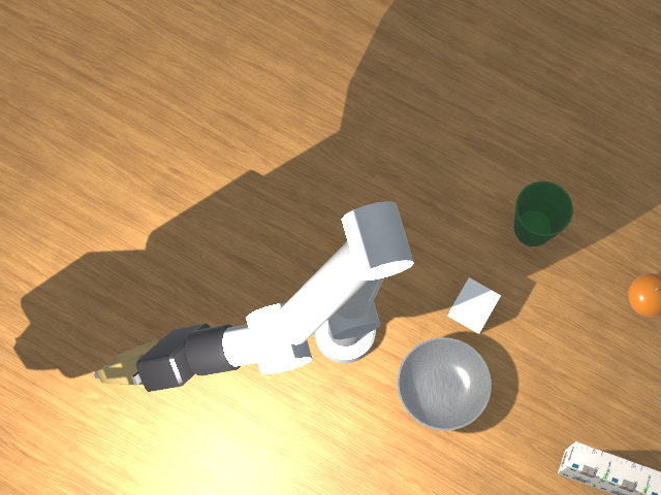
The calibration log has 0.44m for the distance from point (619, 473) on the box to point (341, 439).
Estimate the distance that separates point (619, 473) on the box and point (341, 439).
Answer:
0.44m.
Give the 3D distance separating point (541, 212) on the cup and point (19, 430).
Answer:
0.93m.
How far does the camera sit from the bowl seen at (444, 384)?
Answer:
2.47m.
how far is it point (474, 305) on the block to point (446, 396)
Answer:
0.15m.
